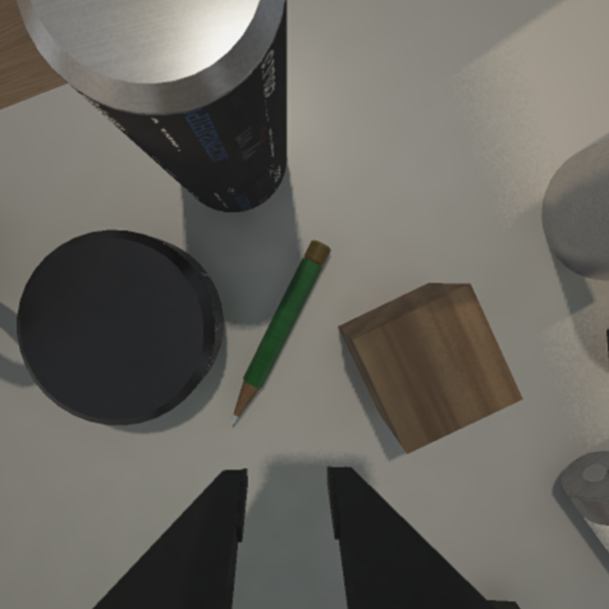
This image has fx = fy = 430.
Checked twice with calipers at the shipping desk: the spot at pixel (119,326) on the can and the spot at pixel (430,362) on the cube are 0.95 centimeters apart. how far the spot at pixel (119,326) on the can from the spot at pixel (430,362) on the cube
0.95 centimeters can't be right. It looks like about 12.8 centimeters.
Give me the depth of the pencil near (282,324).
About 20.9 centimeters from the camera.
